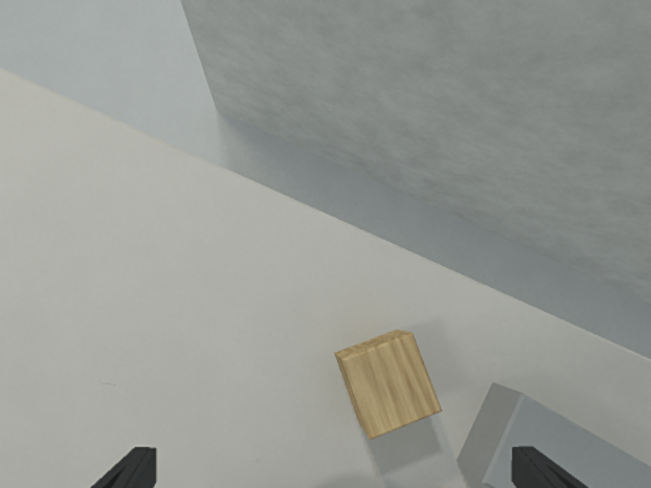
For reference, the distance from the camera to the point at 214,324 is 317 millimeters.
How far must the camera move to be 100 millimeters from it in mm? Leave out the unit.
217
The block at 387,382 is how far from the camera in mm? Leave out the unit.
282
